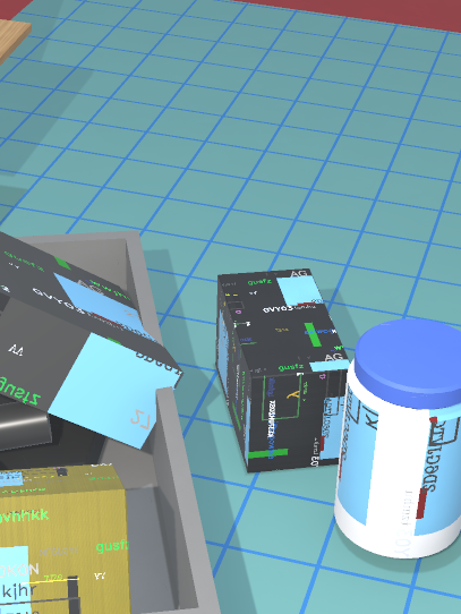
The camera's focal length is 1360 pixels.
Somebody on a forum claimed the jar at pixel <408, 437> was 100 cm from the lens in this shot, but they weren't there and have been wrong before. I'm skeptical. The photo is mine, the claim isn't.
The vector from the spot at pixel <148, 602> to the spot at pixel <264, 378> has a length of 16 cm.
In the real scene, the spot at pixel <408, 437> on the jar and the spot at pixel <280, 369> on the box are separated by 11.8 cm, point to point.
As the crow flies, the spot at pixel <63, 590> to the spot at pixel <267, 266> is 49 cm.
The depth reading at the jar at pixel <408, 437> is 78 cm.
